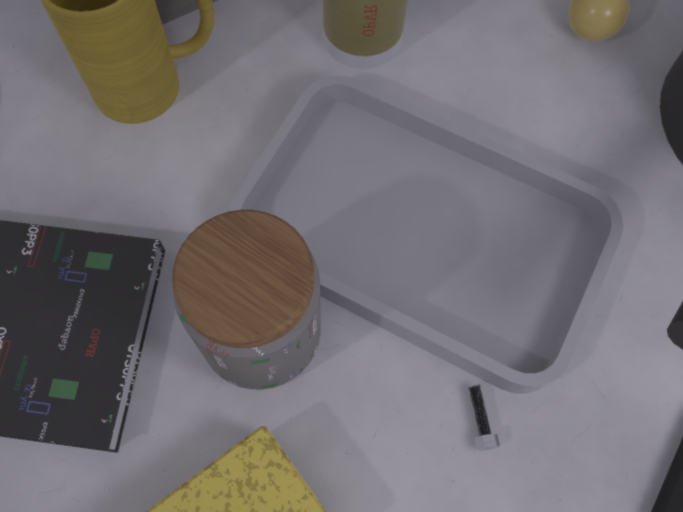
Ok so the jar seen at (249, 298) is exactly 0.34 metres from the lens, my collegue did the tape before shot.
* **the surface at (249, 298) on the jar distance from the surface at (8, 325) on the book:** 0.184 metres
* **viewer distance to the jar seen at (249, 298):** 0.34 metres
